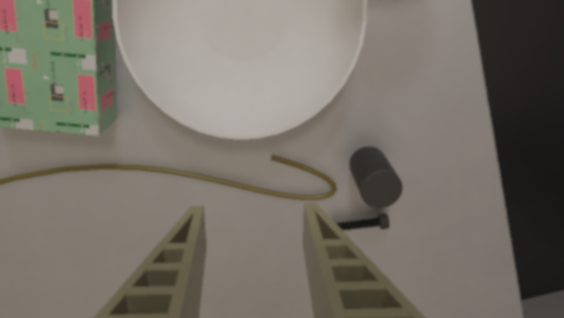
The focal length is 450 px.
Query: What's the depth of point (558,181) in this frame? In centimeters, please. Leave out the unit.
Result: 145.6
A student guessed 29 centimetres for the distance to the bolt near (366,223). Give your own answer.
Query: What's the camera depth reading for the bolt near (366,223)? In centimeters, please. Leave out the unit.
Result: 45.6
